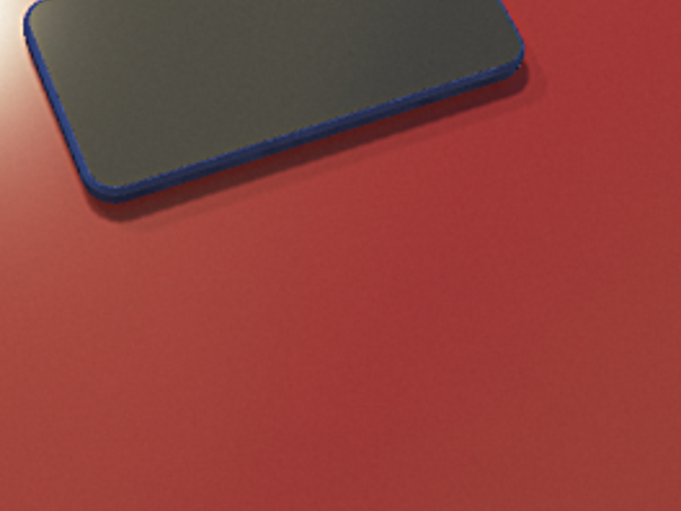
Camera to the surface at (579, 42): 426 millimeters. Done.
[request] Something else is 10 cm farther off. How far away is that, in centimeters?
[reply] 52.6 cm.
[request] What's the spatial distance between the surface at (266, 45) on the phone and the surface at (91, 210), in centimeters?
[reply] 7.3 cm.
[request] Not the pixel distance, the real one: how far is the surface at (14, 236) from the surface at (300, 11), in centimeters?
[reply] 11 cm.
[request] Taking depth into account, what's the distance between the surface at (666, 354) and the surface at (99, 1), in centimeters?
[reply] 19.4 cm.
